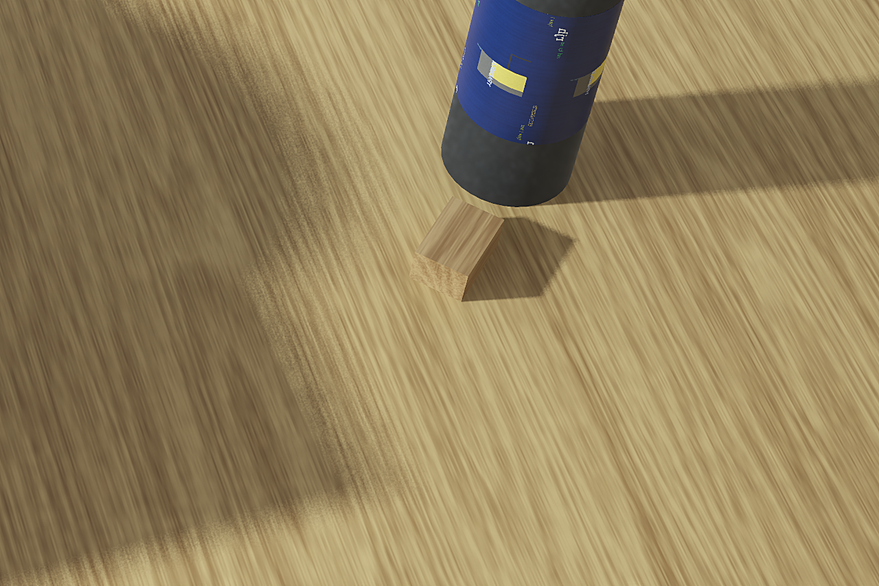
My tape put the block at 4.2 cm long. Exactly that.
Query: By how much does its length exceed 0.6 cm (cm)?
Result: That comes to 3.6 cm.
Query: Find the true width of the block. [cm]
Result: 2.7 cm
